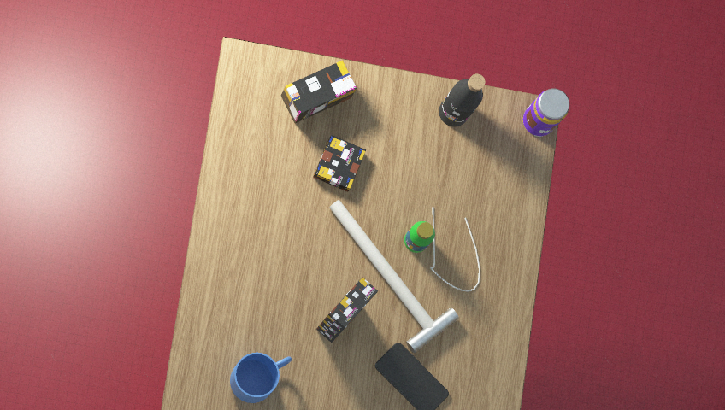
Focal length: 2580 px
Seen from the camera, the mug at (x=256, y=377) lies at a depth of 4.87 meters.
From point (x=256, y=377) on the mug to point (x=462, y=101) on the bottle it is 0.65 meters.
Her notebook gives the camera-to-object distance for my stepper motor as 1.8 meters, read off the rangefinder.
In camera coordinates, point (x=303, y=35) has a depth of 5.97 meters.
